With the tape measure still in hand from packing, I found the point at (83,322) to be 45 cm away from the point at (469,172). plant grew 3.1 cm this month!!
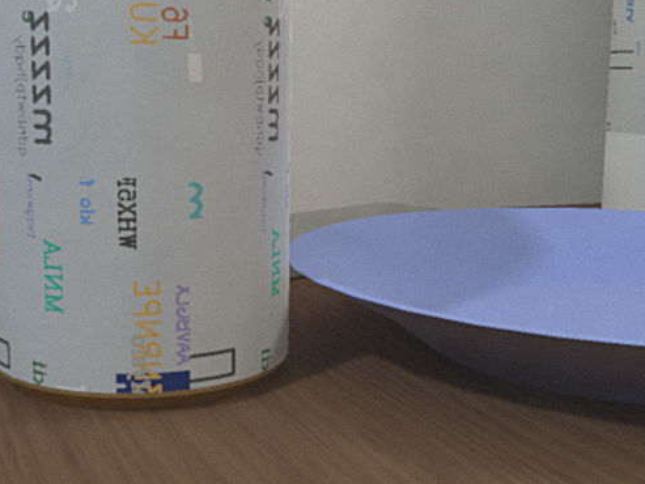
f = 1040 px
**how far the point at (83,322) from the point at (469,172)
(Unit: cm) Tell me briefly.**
The distance from the point at (83,322) to the point at (469,172) is 45 cm.

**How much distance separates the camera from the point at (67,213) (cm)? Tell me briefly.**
Relative to the camera, the point at (67,213) sits at a depth of 26.9 cm.

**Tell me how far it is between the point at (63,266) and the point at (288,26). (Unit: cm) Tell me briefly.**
The point at (63,266) and the point at (288,26) are 9.3 cm apart.

